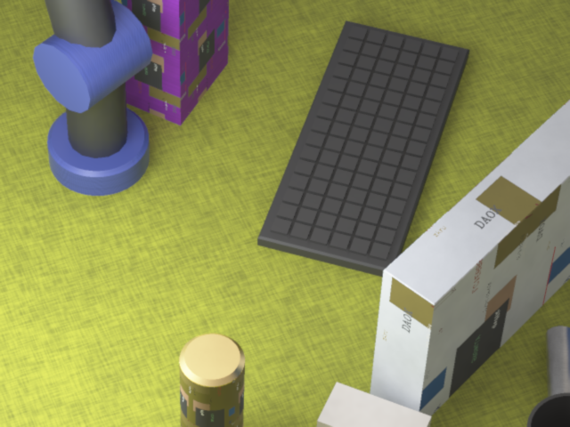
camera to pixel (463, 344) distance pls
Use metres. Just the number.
1.72
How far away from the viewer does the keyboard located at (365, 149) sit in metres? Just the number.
1.93
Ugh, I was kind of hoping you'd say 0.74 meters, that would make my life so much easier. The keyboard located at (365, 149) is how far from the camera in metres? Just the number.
1.93
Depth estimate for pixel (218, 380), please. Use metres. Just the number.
1.61
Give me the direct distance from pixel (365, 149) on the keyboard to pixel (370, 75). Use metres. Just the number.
0.1
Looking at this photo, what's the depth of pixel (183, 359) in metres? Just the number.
1.62
